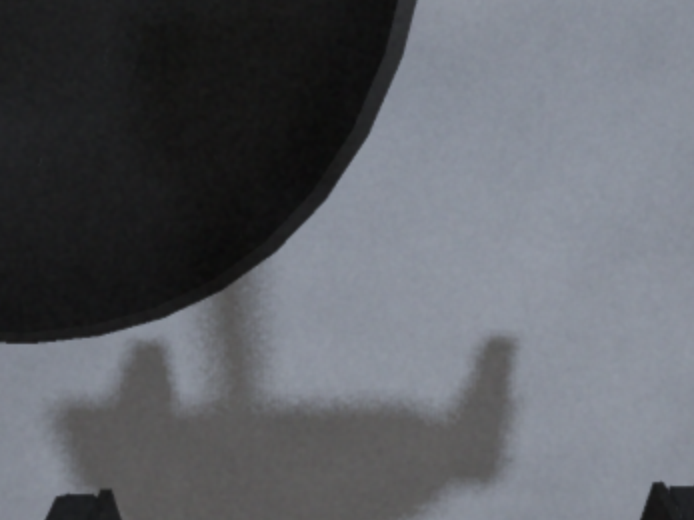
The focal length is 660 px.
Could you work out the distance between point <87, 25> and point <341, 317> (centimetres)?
9.4

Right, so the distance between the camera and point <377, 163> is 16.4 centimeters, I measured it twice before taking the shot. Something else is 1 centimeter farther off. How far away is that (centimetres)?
17.4

